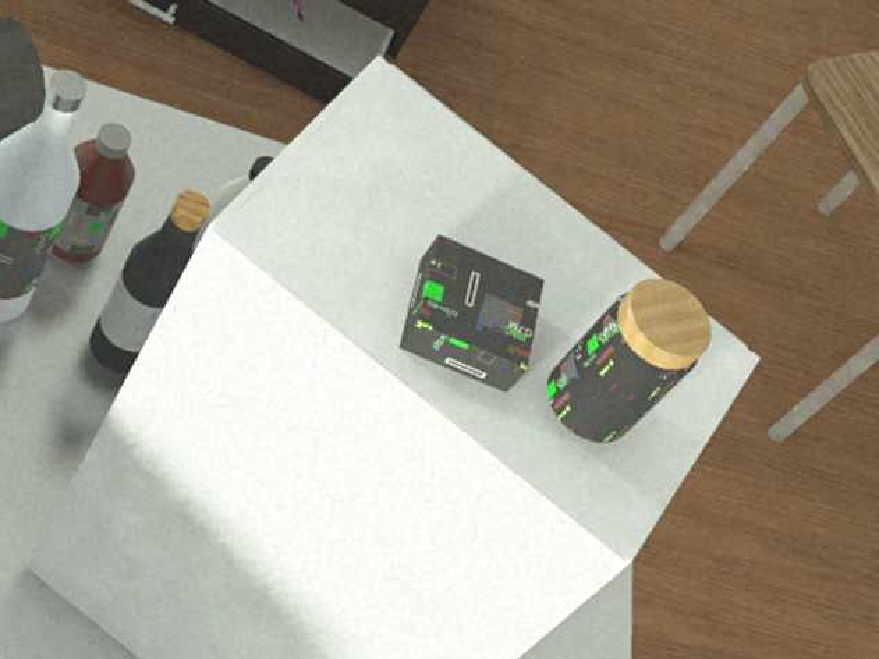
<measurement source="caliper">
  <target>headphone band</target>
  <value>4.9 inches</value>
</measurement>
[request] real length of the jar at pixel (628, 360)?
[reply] roughly 4.6 inches
